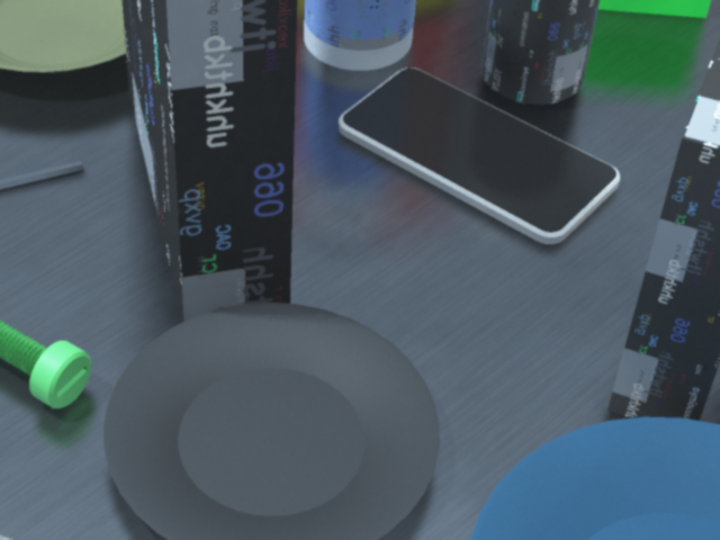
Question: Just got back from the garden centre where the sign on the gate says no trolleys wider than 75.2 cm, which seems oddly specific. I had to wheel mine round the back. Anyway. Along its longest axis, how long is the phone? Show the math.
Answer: Distance from the camera: about 80.6 cm
Edge pixels: (363, 97), (592, 212)
Size in the image = sqrt((592 - 363)^2 + (212 - 97)^2) = 256 px
Focal length: about 1430 px
True size = distance from the camera * size in the image / focal length = 80.6 * 256 / 1430 = 14.4 cm
